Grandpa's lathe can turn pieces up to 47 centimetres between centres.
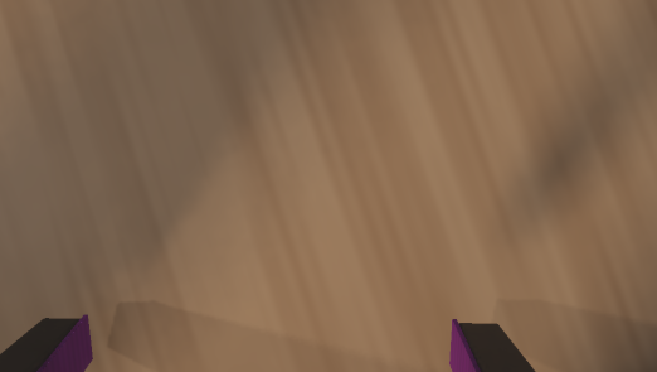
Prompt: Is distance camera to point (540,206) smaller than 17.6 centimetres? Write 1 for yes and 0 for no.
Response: 1

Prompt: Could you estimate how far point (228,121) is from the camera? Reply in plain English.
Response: Seen from the camera, point (228,121) lies at a depth of 11 centimetres.

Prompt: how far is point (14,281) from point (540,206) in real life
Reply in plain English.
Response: The direct distance between point (540,206) and point (14,281) works out to 11.2 centimetres.

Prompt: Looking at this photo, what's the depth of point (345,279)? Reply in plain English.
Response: Seen from the camera, point (345,279) lies at a depth of 11.2 centimetres.

